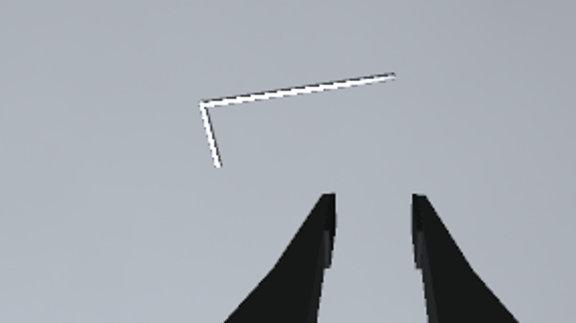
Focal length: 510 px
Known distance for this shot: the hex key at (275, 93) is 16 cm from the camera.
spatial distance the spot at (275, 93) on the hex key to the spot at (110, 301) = 9.9 cm
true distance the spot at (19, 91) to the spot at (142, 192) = 4.7 cm
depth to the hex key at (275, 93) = 16 cm
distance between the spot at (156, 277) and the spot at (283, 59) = 9.1 cm
